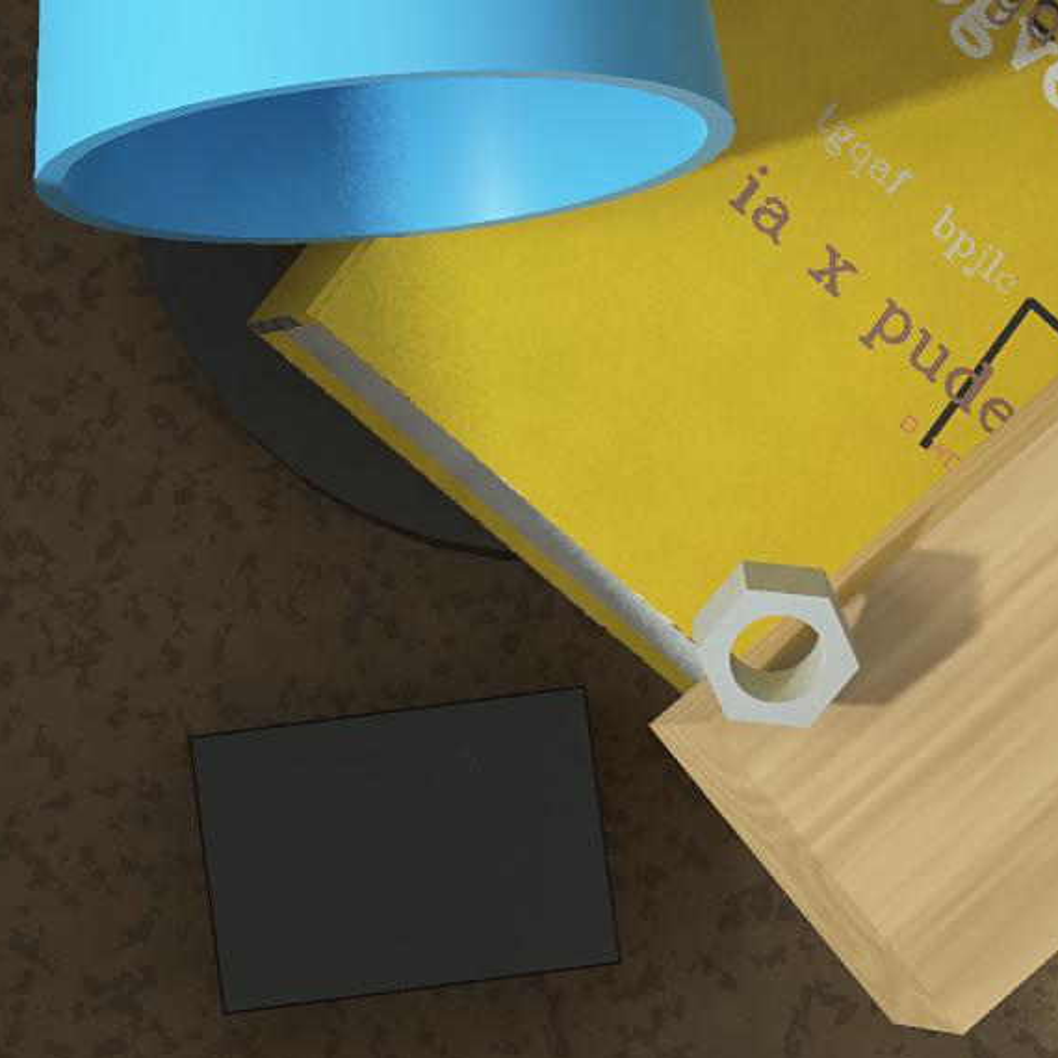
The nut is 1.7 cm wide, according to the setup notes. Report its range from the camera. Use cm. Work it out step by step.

True span ≈ 1.7 cm, as given
Edges: (708, 673), (842, 614)
Span in the image = √((842 - 708)² + (673 - 614)²) = 146 px
Focal length ≈ 5620 px
Depth = focal length · true span / span in the image = 5620 · 1.7 / 146 = 65.4 cm
